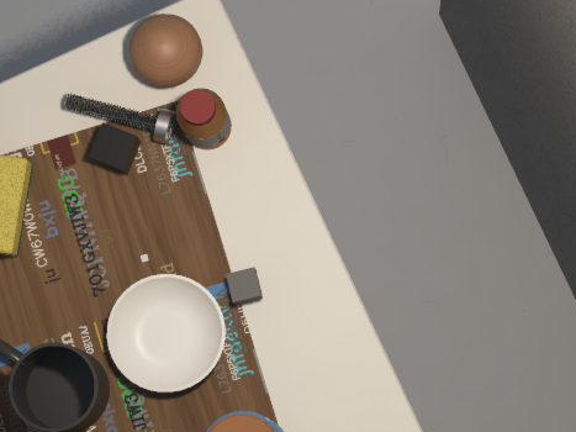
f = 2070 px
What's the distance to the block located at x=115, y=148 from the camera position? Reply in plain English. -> Roughly 1.88 m from the viewpoint.
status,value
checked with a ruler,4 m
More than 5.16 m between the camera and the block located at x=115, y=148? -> no
